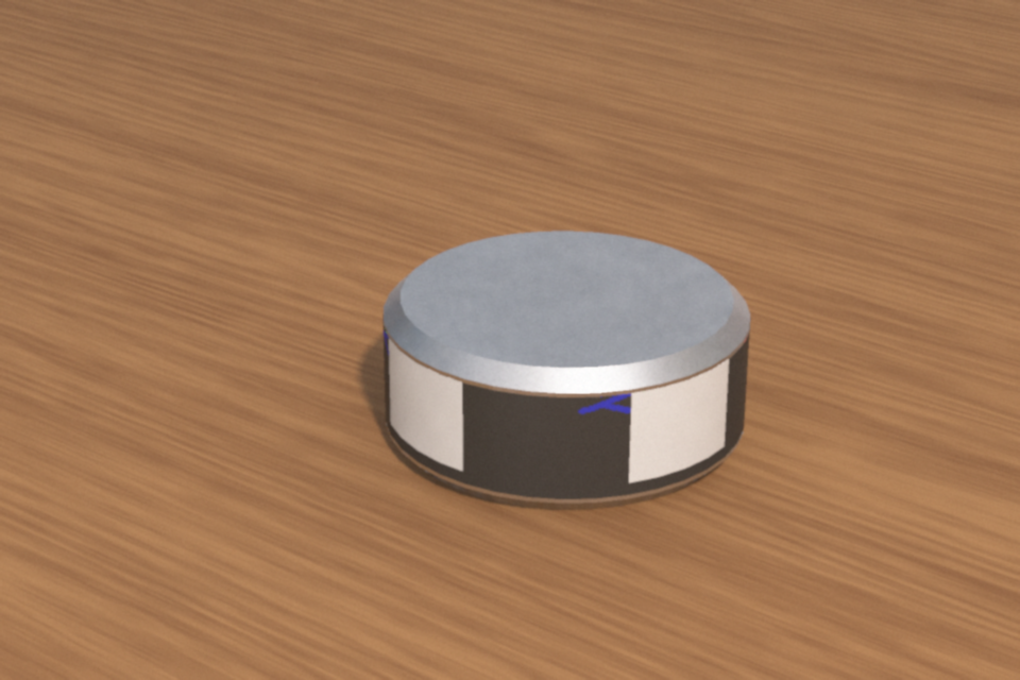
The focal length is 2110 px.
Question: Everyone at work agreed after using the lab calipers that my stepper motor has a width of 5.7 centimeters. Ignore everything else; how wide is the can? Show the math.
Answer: Depth ≈ 47.8 cm
Opposite edges: (385, 370), (747, 370)
Size in the image = 747 - 385 = 362 px
Physical size = depth * size in the image / focal length = 47.8 * 362 / 2110 = 8.2 cm
